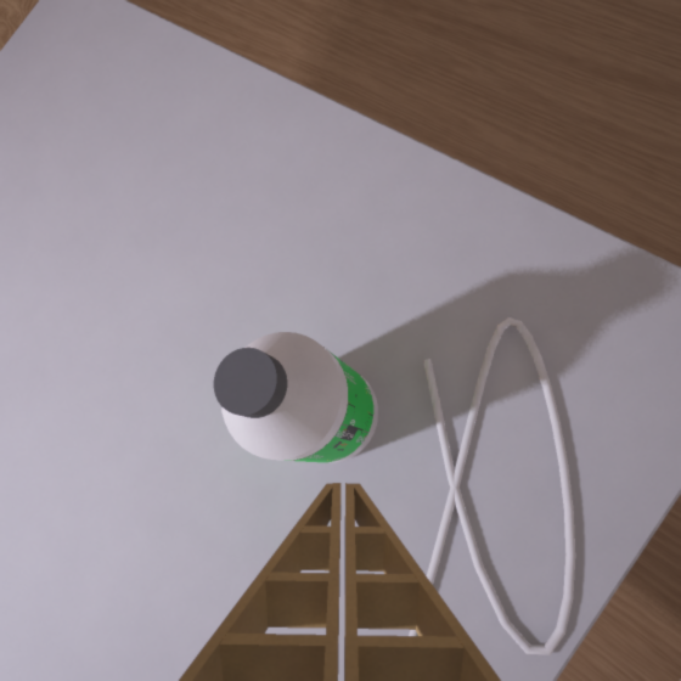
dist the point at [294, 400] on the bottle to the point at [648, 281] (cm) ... 23.3
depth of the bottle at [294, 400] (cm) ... 24.1
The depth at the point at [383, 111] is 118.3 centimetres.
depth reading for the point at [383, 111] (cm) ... 118.3
